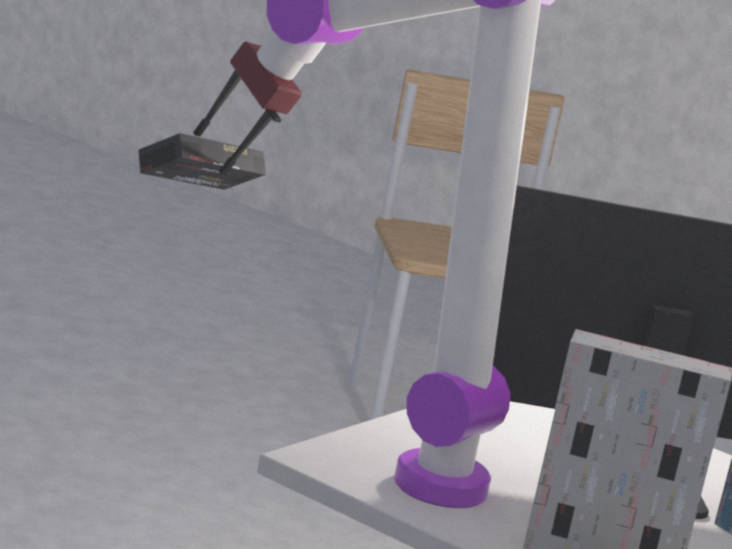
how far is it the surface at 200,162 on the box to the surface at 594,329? 0.62 meters
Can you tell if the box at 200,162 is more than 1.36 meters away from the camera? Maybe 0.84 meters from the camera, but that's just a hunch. yes
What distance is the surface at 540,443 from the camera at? 2.67 meters
